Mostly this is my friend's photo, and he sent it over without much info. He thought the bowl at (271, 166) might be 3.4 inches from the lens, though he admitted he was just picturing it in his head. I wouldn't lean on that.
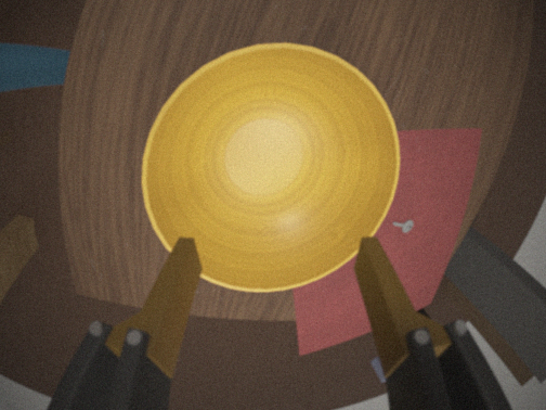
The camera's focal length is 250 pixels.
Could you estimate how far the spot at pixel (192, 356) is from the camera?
66.2 inches

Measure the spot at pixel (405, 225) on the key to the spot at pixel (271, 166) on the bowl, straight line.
8.7 inches

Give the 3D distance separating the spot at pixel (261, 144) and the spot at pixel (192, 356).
81 inches

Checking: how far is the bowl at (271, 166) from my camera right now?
9.4 inches

